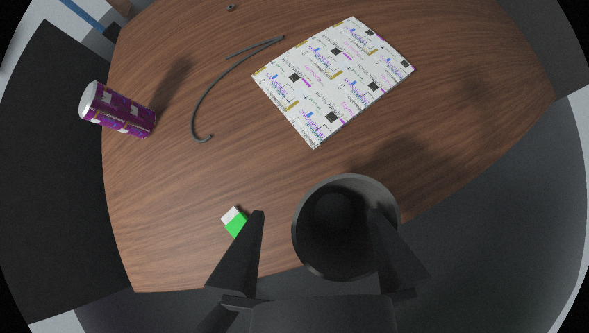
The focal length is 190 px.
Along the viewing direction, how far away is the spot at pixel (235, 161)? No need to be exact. 0.24 m
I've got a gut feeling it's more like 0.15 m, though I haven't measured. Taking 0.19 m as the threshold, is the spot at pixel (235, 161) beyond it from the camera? yep
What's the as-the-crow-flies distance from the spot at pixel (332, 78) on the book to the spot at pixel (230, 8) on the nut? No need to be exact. 0.26 m
